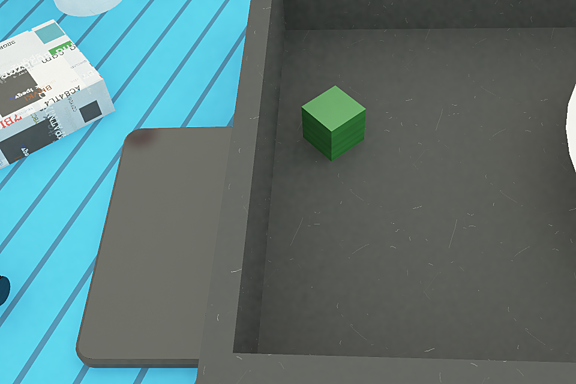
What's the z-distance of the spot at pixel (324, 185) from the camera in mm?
about 376 mm
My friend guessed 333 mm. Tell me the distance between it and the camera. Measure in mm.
about 376 mm
